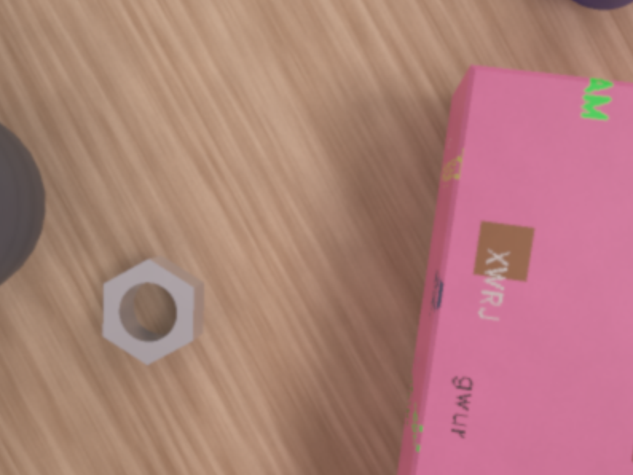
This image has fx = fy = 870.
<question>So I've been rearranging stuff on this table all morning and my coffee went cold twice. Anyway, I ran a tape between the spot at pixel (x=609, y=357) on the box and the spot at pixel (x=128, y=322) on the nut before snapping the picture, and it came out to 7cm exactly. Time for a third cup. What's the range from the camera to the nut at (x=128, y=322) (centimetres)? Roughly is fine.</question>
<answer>13cm</answer>
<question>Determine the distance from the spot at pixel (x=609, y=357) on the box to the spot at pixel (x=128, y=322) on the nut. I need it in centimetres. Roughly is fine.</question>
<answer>7cm</answer>
